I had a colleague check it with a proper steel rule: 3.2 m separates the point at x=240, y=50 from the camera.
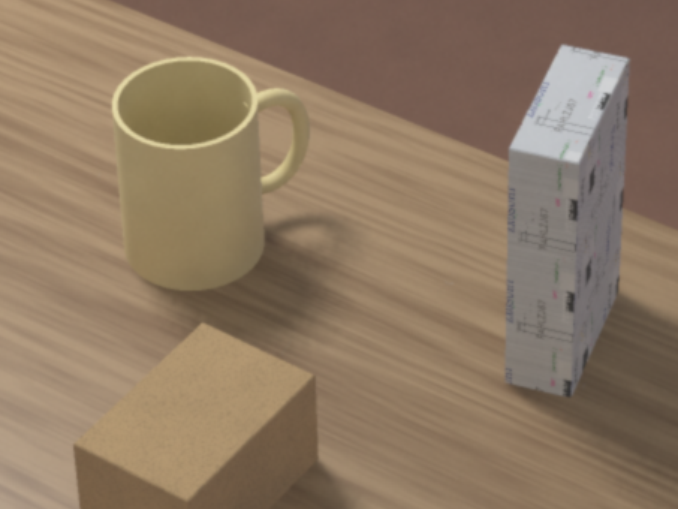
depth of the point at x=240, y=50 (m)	3.2
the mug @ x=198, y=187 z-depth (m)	1.82
